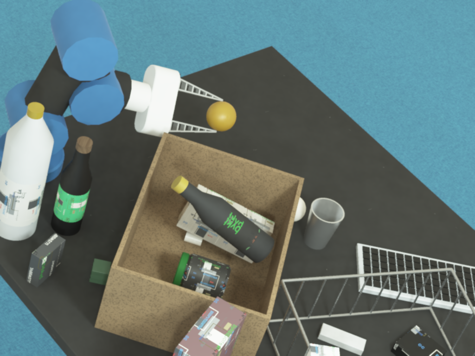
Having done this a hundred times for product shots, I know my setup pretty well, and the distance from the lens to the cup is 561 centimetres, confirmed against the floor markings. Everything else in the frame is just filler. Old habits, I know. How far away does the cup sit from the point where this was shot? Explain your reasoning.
Distance from the camera = 561.0 cm (your figure)
So the depth is 561.0 cm.
